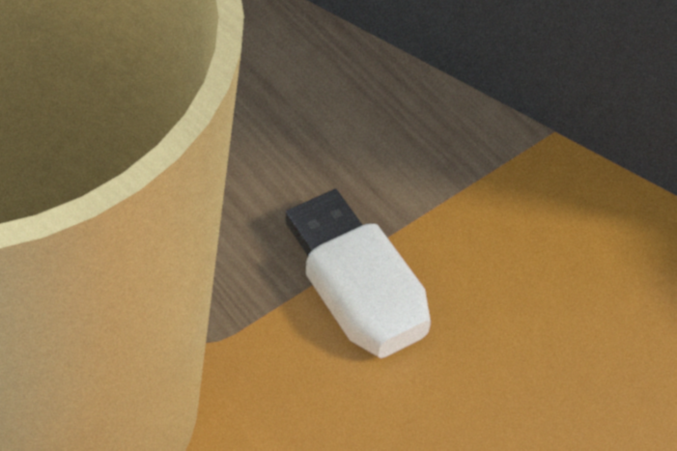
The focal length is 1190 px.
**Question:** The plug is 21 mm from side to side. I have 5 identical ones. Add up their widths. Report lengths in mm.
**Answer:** 105 mm

